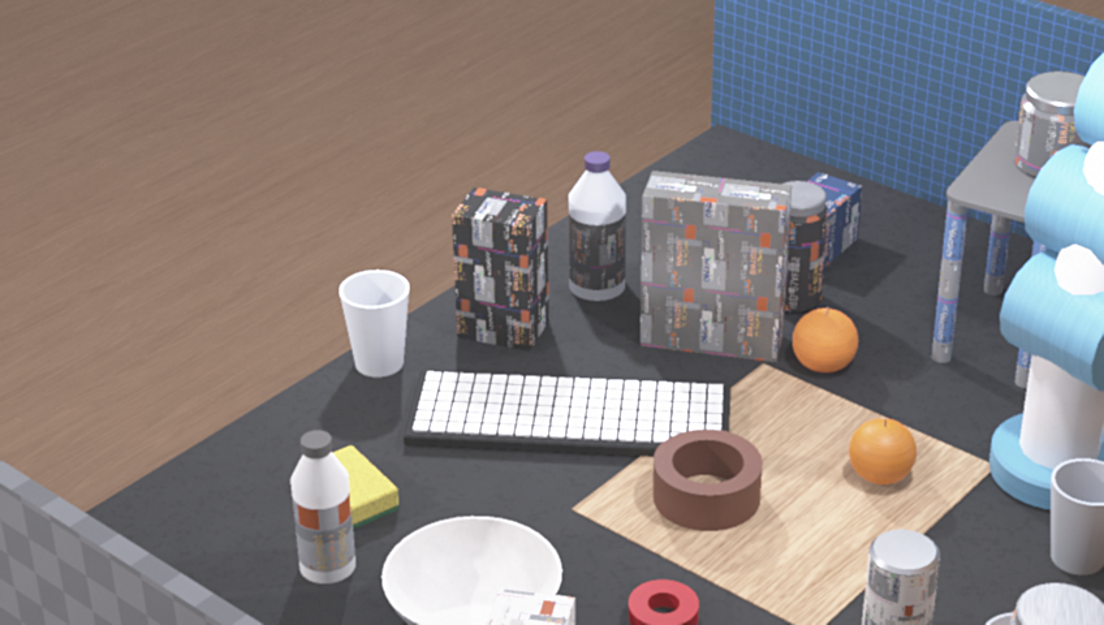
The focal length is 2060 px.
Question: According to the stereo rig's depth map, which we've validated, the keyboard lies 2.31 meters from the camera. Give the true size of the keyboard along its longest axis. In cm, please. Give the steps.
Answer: Depth = 231.0 cm (given)
Edge pixels: (411, 407), (729, 421)
Apparent size = √((729 - 411)² + (421 - 407)²) = 318 px
True size = depth · apparent size / focal length = 231.0 · 318 / 2060 = 35.7 cm
